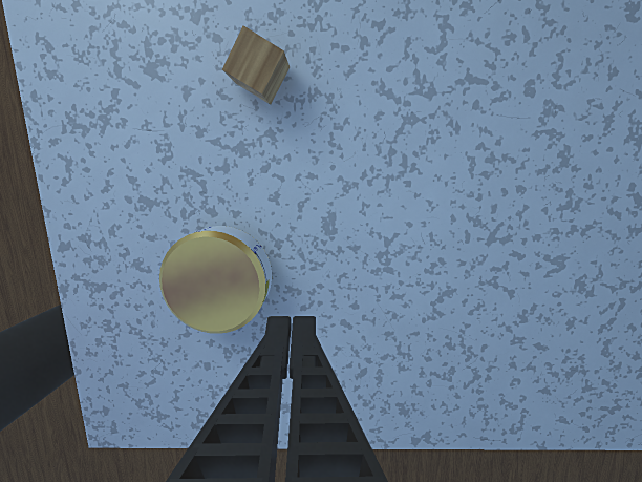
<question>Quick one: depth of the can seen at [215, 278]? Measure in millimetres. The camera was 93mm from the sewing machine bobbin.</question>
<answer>241</answer>
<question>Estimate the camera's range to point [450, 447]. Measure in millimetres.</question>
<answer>304</answer>
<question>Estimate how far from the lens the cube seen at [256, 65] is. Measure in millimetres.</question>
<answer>214</answer>
